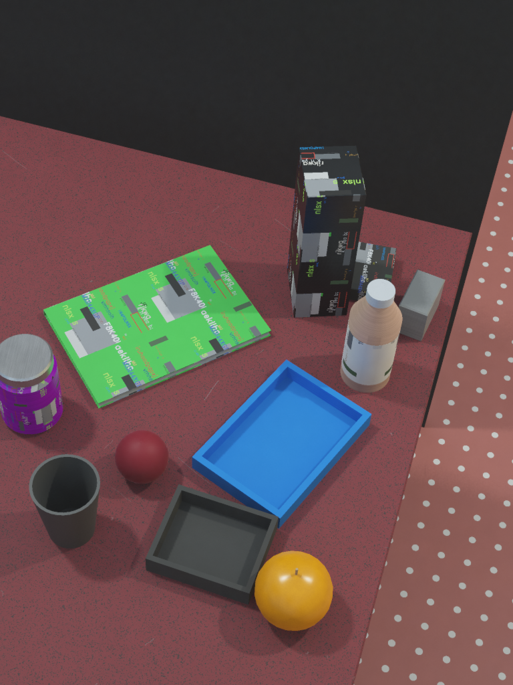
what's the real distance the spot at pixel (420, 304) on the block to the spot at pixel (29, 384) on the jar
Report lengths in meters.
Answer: Roughly 0.46 metres.
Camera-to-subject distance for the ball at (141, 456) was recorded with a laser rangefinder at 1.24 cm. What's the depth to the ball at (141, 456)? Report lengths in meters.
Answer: 1.24 cm can't be right. It looks like about 1.24 metres.
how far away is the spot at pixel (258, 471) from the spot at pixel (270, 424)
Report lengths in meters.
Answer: Roughly 0.06 metres.
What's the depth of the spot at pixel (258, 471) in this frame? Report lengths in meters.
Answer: Roughly 1.29 metres.
